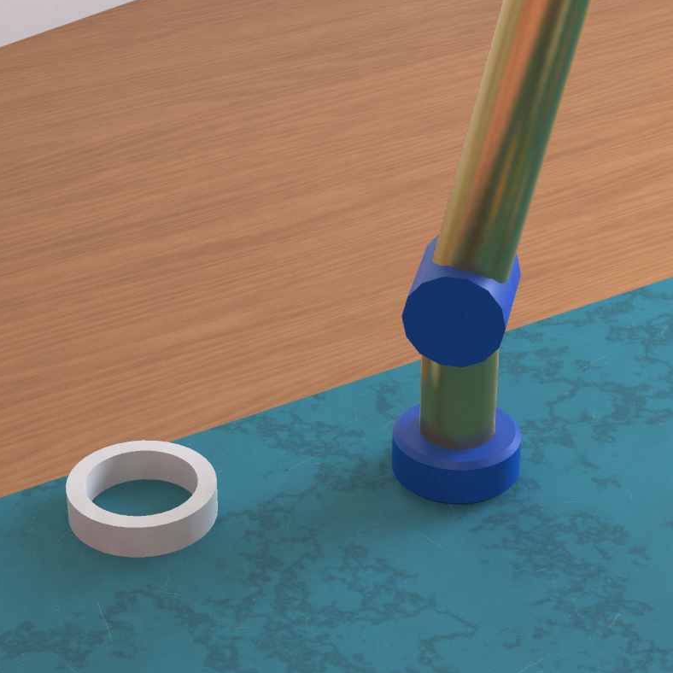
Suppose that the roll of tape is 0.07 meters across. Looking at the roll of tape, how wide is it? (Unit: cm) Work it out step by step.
Real size ≈ 7.0 cm, as given
Answer: 7.0 cm
